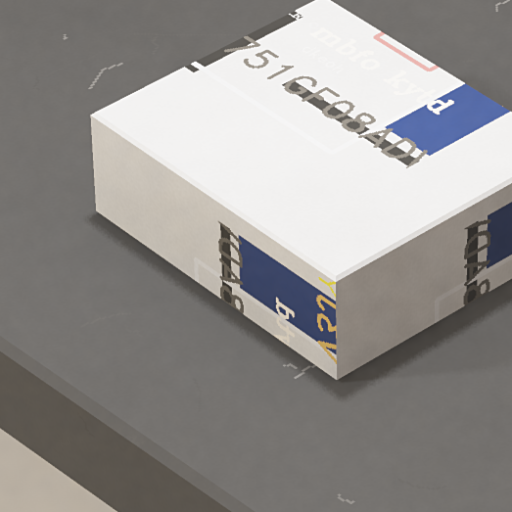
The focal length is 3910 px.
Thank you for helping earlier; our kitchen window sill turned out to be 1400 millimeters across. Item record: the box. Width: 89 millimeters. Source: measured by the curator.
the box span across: 89 millimeters.
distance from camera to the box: 859 millimeters.
